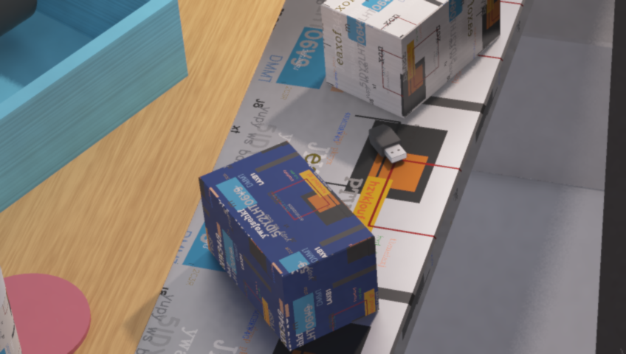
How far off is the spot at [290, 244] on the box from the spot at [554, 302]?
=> Around 1221mm
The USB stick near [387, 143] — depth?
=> Around 1313mm
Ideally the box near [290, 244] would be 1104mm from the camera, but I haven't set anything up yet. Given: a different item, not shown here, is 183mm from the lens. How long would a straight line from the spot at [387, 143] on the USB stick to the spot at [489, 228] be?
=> Around 1143mm
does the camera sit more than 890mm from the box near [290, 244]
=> Yes
